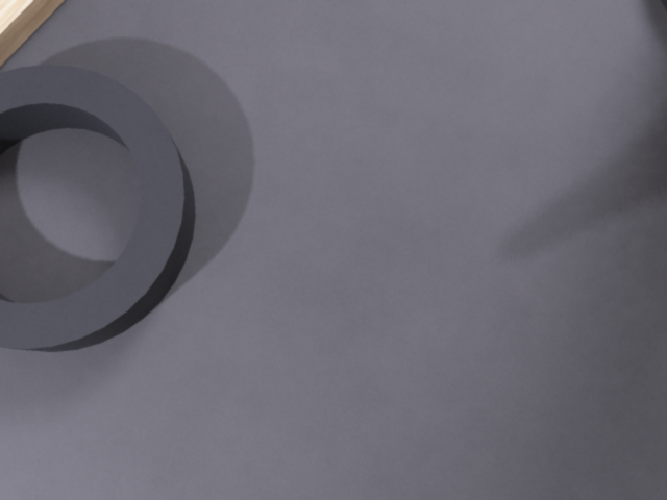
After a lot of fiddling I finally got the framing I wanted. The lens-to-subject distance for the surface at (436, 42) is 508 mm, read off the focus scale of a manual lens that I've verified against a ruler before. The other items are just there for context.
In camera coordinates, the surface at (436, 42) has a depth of 508 mm.
